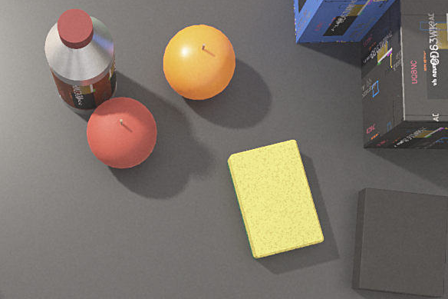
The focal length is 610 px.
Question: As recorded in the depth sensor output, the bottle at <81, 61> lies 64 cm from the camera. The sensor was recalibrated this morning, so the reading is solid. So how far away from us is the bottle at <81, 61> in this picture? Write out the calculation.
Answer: Distance ≈ 64.0 cm (given)
No estimate is needed, so the answer is 64.0 cm.
